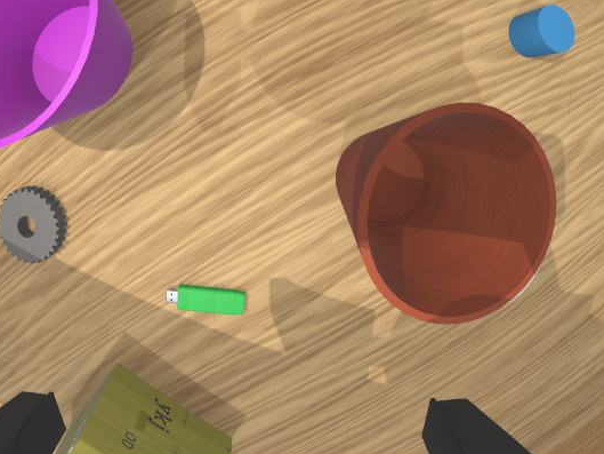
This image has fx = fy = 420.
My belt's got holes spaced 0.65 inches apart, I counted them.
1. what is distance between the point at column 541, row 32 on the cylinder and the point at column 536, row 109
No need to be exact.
It comes to 2 inches.
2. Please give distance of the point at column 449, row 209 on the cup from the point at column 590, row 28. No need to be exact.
Estimated: 7 inches.
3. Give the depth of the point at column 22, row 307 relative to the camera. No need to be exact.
I'd estimate 9 inches.
